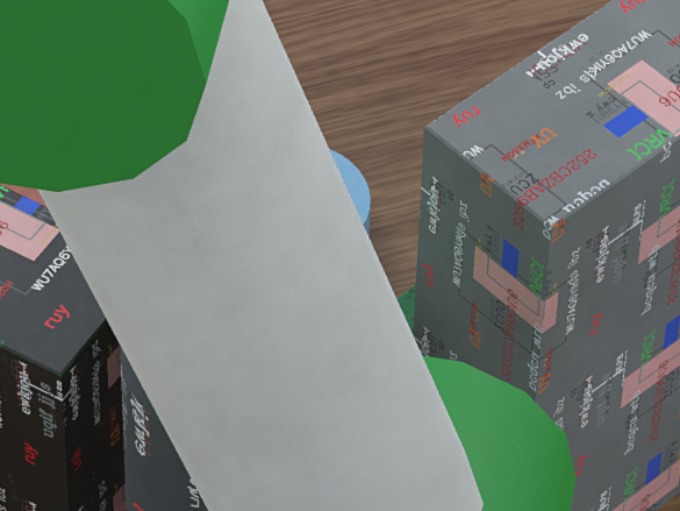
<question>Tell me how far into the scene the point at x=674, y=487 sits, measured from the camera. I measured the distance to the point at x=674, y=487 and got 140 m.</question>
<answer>That 140 m doesn't fit this picture. I'd estimate 139 centimeters.</answer>
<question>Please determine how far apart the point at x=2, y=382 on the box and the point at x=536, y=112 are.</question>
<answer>About 21 centimeters.</answer>
